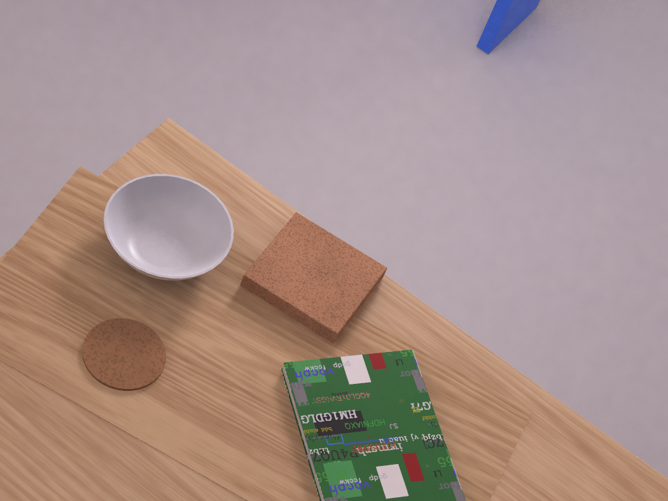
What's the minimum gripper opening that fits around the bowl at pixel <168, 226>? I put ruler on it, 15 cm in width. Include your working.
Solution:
Real size ≈ 15.0 cm, as given
Answer: 15.0 cm
